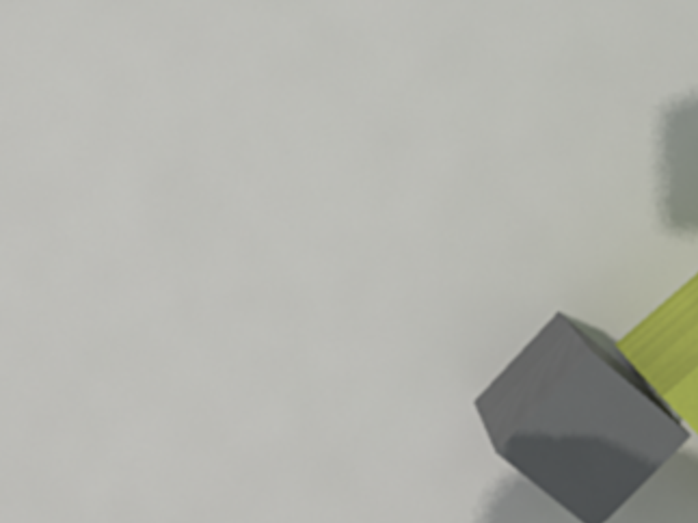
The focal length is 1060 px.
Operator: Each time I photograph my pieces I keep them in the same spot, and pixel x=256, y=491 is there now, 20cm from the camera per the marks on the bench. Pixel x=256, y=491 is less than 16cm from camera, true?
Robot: no
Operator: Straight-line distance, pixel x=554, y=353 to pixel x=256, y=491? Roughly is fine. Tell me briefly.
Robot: Straight line: 6cm.
